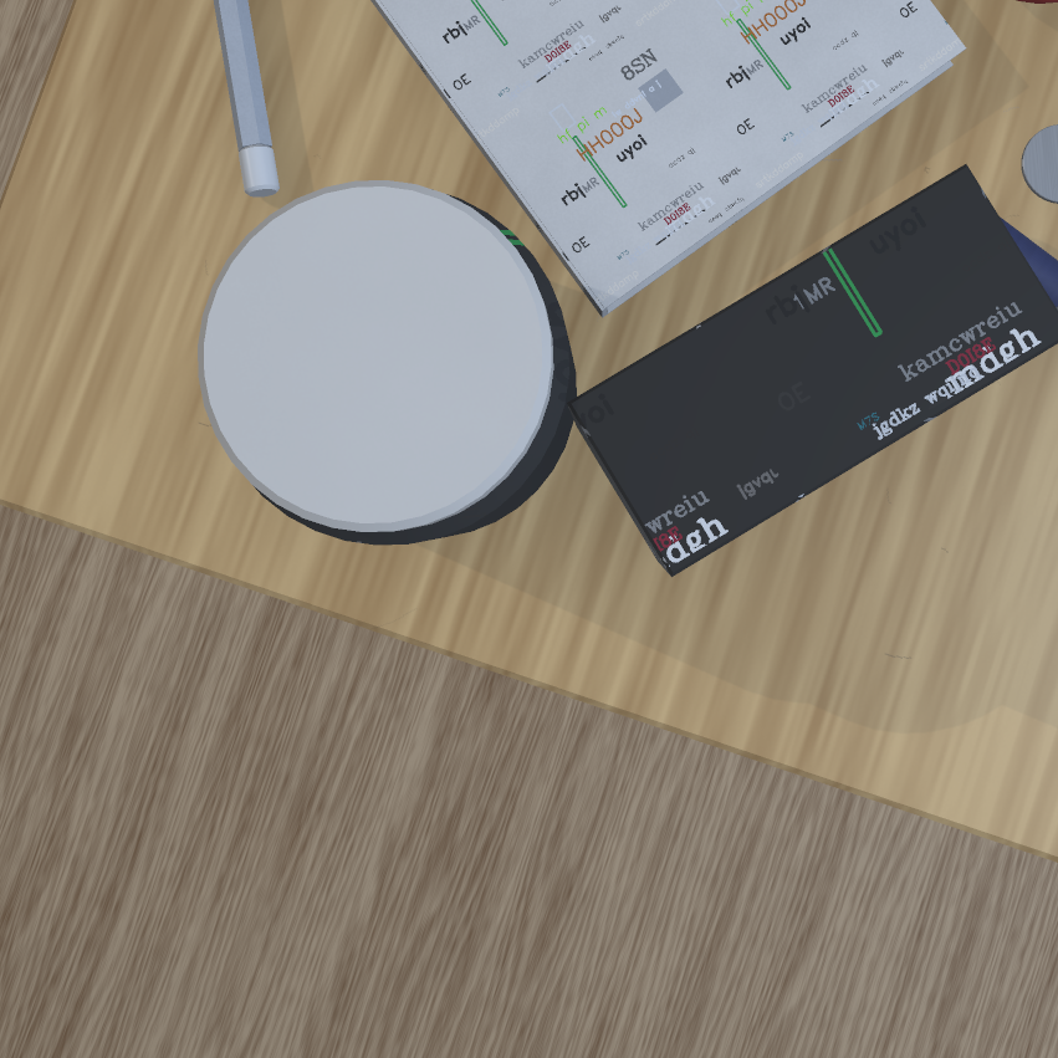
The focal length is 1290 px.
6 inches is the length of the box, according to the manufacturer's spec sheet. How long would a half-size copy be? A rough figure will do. 3 inches
